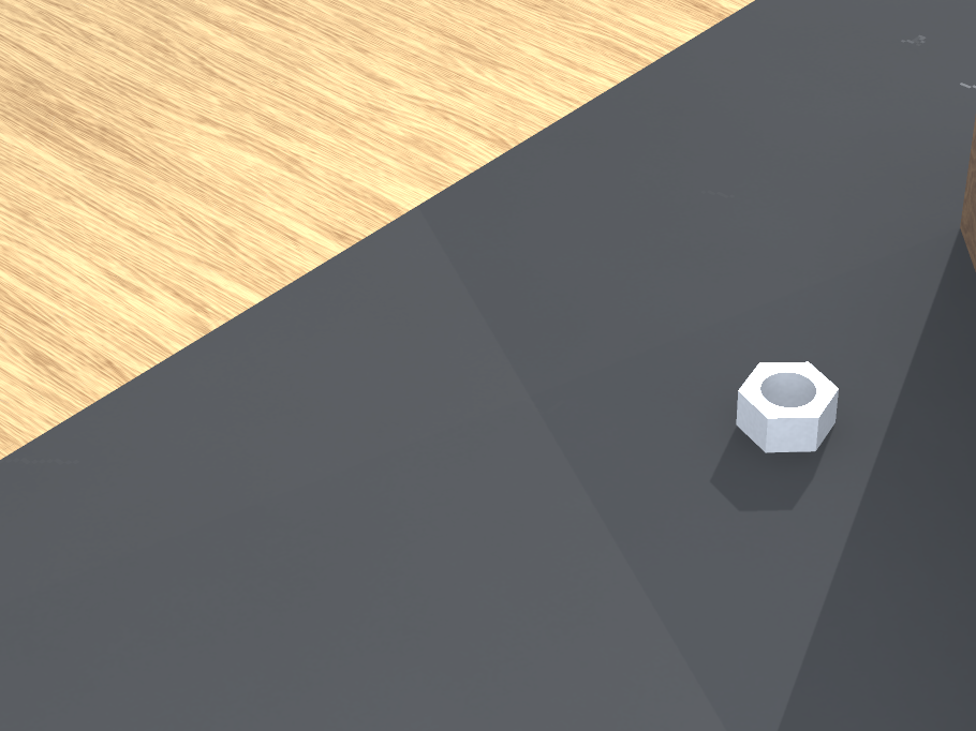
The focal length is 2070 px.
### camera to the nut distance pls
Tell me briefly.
In camera coordinates, the nut has a depth of 31 centimeters.

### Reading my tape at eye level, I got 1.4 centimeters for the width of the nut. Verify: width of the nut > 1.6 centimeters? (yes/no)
no

